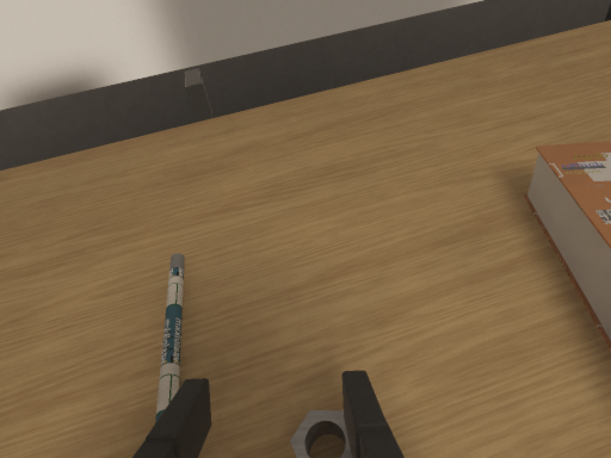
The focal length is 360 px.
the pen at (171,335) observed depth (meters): 0.158
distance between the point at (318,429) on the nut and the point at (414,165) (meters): 0.187
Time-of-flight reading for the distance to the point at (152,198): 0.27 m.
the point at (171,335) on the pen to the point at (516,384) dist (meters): 0.135
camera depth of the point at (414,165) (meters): 0.251
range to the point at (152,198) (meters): 0.27
